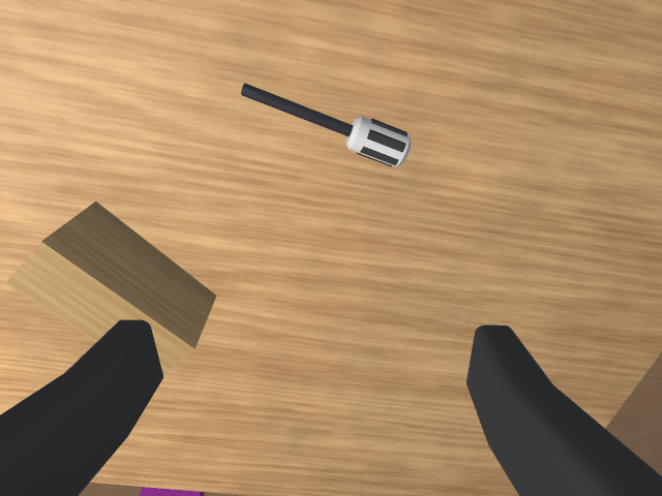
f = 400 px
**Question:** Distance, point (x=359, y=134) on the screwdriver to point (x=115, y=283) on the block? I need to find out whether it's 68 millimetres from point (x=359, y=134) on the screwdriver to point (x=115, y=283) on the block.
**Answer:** Approximately 191 millimetres

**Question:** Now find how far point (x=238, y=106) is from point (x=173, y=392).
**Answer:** Approximately 289 millimetres

